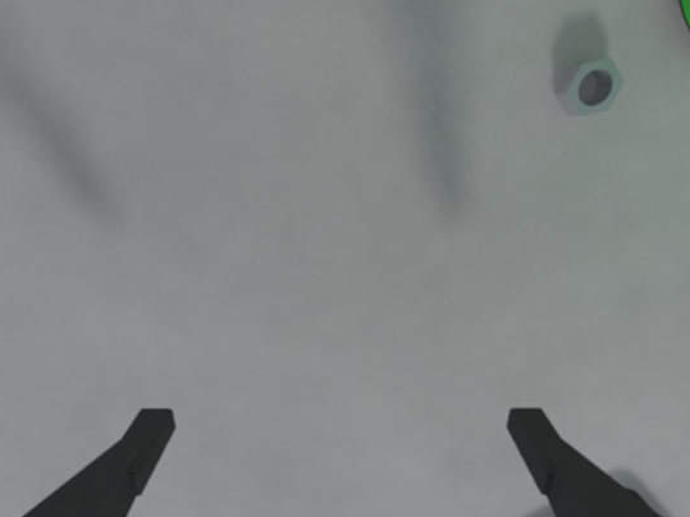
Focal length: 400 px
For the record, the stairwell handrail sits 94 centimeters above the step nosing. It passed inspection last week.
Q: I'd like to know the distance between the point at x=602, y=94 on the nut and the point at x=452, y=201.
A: 4.7 centimeters
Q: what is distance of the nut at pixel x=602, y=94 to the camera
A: 11.1 centimeters
